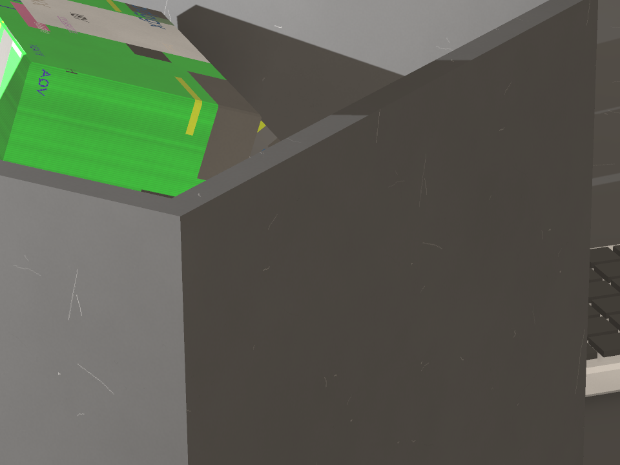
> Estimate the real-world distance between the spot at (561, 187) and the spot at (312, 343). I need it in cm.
17
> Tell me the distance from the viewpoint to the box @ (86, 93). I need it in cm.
85
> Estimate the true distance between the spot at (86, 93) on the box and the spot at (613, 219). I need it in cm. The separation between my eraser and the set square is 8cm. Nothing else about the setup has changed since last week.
51
